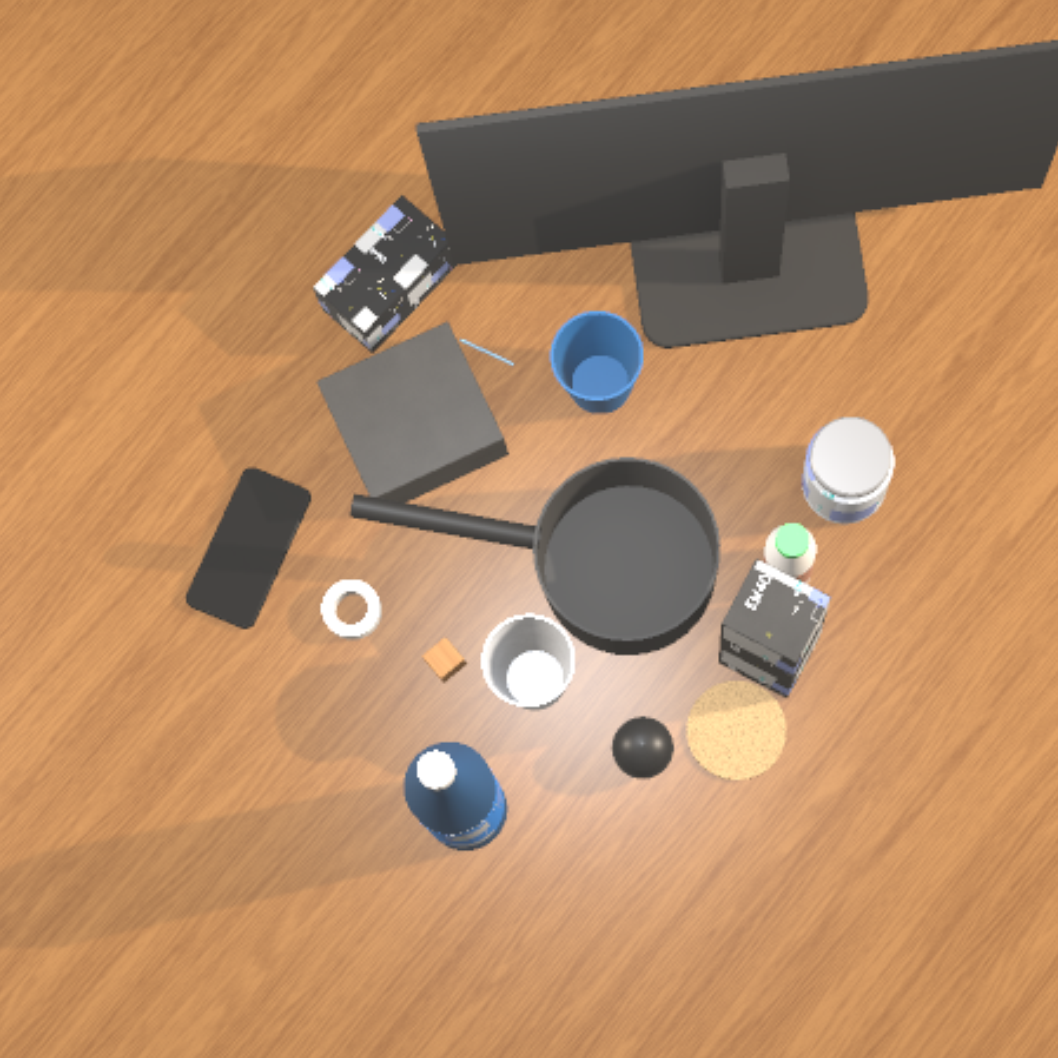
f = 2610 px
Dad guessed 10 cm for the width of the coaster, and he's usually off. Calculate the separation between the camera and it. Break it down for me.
Actual size ≈ 9.2 cm
Edge pixels: (686, 730), (785, 730)
Size in the image = 785 - 686 = 99 px
Depth = focal length × actual size / size in the image = 2610 × 9.2 / 99 = 242.5 cm
